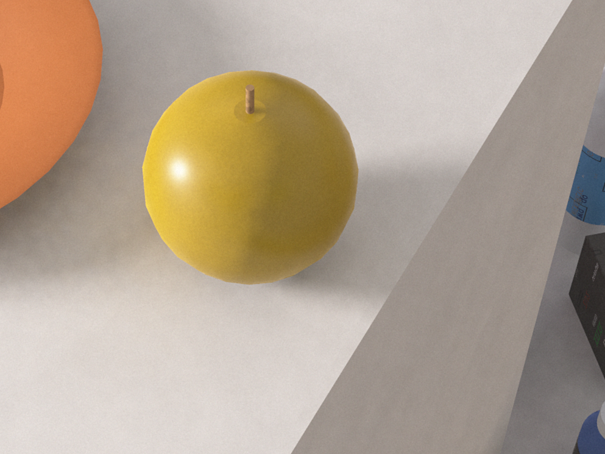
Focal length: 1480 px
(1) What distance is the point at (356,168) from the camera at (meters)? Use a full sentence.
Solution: The range from the camera to the point at (356,168) is 0.459 m.
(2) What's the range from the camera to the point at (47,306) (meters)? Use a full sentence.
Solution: The camera is separated from the point at (47,306) by 0.47 m.
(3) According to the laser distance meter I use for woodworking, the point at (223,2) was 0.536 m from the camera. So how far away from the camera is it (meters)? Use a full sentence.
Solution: Along the camera's viewing axis, the point at (223,2) is 0.536 m out.
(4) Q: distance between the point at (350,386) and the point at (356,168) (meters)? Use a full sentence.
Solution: The Euclidean distance from the point at (350,386) to the point at (356,168) measures 0.07 m.
